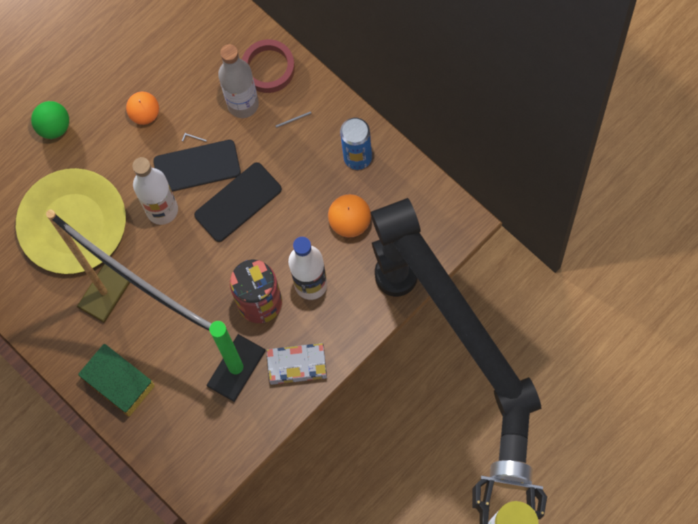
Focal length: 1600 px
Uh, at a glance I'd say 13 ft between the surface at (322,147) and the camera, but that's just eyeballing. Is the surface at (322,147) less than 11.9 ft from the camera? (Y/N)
Y.
